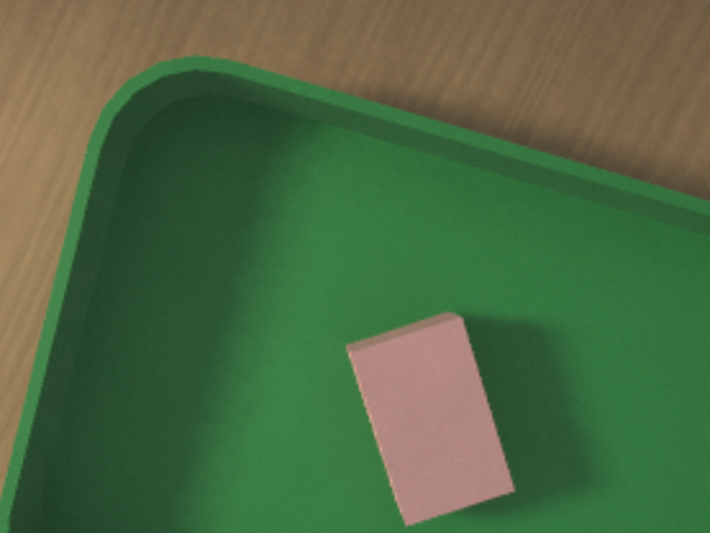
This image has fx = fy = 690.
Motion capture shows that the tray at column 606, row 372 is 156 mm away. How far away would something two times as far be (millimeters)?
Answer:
312 mm
